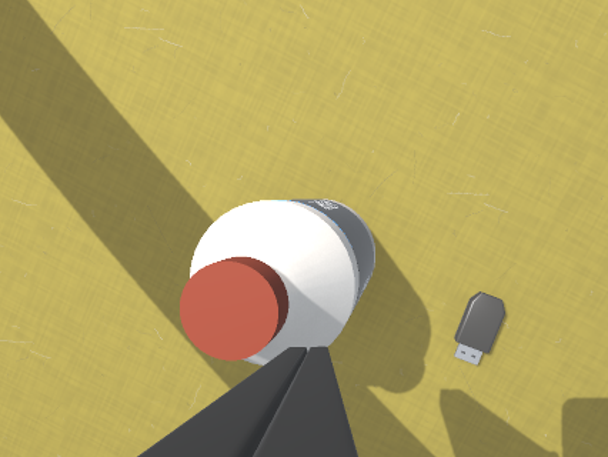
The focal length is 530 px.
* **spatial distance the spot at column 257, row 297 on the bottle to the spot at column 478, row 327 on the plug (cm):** 17.2
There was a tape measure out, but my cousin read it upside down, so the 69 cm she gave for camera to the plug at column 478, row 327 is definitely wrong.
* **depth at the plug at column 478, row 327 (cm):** 28.5
